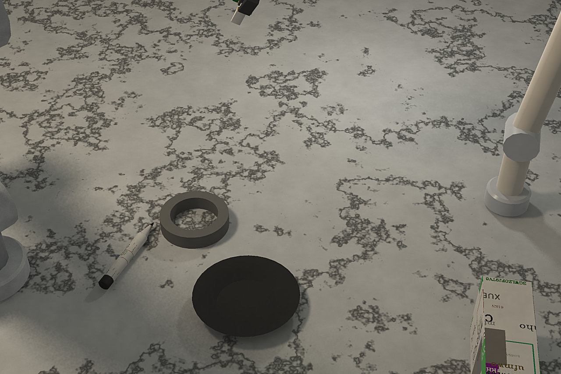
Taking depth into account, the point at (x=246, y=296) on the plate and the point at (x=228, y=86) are 0.558 m apart.
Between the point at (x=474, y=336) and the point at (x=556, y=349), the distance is 0.124 m.
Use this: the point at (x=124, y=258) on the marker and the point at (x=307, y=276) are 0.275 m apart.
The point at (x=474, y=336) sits 1.064 m from the camera.
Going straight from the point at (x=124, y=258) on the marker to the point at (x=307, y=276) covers 0.275 m.
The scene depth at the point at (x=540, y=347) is 1.095 m.
